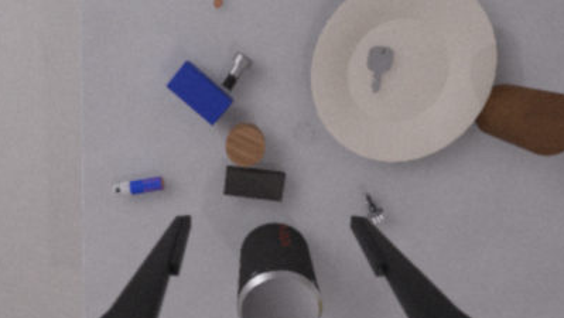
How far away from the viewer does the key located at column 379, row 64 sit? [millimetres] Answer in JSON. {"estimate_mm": 423}
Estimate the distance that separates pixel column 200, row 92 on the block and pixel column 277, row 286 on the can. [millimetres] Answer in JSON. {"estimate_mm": 186}
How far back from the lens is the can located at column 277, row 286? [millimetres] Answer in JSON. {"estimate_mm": 362}
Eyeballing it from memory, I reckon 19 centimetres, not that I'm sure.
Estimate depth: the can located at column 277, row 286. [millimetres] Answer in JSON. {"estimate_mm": 362}
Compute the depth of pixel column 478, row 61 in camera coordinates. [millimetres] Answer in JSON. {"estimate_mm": 422}
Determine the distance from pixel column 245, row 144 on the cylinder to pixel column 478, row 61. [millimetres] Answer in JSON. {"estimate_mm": 224}
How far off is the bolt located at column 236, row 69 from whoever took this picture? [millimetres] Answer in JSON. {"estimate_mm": 408}
